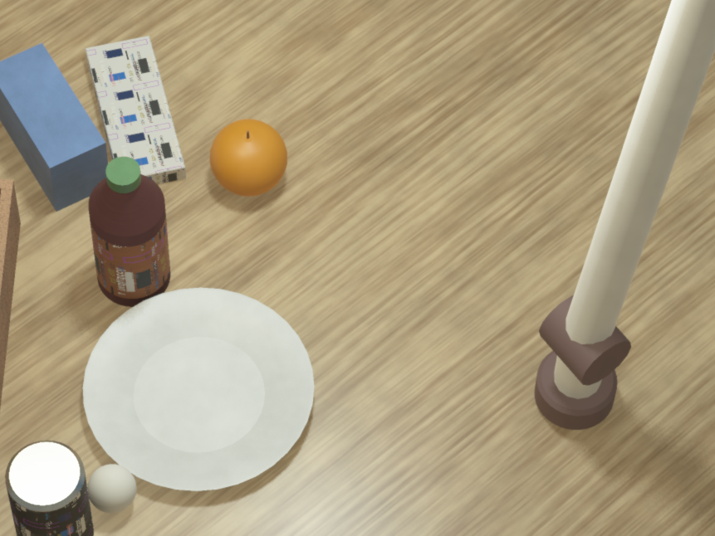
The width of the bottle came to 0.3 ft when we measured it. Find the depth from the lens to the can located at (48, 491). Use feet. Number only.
9.6
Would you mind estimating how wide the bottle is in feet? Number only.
0.3
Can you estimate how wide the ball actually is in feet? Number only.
0.2
